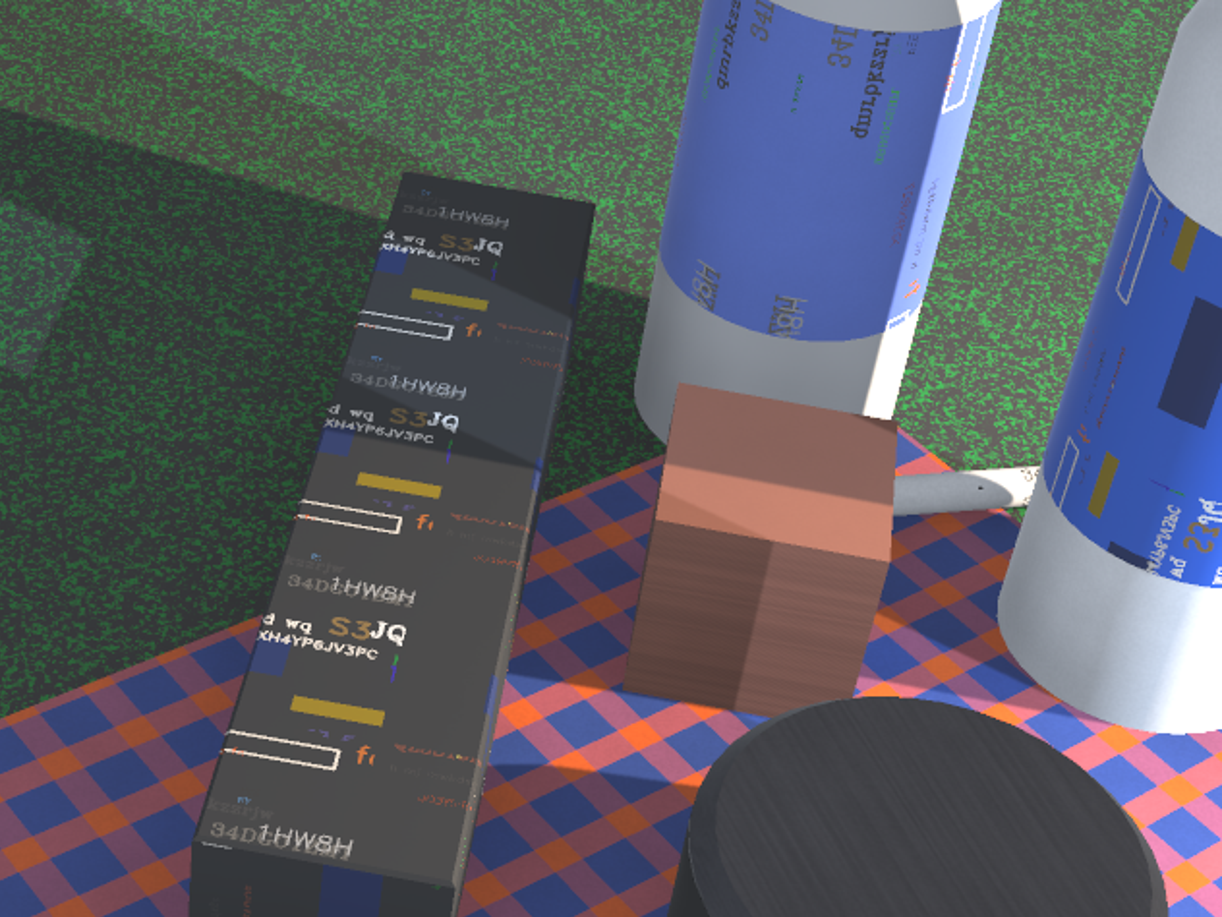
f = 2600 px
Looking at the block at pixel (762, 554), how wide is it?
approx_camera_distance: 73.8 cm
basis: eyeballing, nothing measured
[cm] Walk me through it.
Distance ≈ 50.2 cm
Endpoints: (648, 536), (884, 578)
Apparent span = √((884 − 648)² + (578 − 536)²) = 240 px
True span = distance × apparent span ÷ focal length = 50.2 × 240 ÷ 2600 = 4.6 cm
